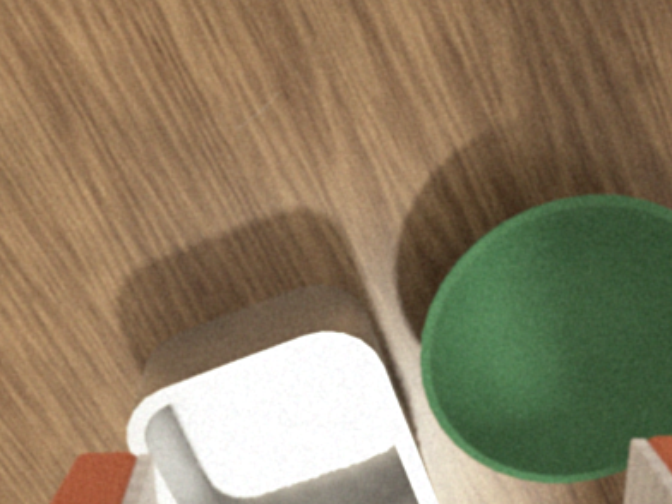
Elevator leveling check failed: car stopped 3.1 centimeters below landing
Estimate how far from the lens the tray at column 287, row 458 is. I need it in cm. 26.8 centimeters
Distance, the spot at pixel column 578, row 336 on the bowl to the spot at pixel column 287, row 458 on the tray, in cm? 10.6 centimeters
